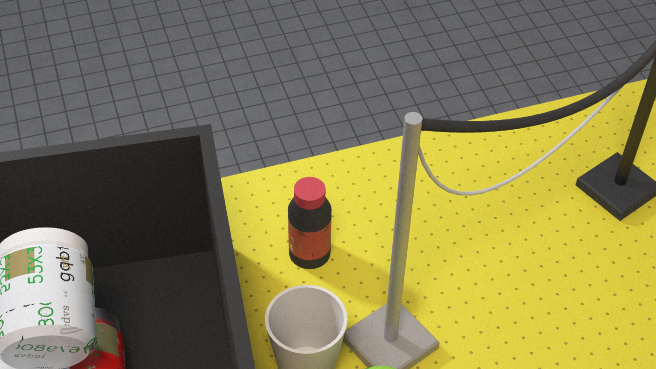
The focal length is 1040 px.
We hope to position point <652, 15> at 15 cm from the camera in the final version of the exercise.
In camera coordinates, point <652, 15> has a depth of 257 cm.
